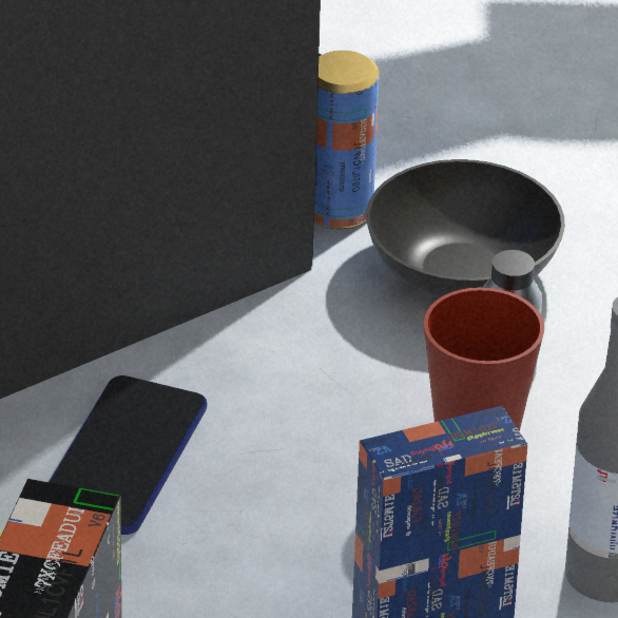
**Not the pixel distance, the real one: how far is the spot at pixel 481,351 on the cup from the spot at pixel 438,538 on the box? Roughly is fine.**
27 cm or so.

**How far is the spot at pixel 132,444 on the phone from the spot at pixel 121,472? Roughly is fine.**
roughly 3 cm

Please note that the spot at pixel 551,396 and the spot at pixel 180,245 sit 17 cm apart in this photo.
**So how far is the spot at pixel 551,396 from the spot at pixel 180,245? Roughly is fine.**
Straight line: 17 cm.

